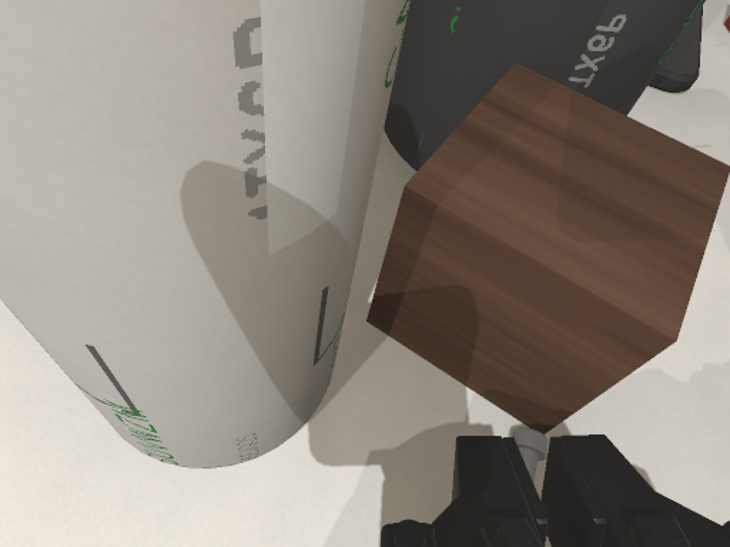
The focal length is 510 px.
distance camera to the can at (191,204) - 4 centimetres.
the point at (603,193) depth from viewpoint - 10 centimetres.
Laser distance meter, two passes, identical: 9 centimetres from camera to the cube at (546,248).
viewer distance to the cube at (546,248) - 9 centimetres.
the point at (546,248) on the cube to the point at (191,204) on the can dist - 7 centimetres.
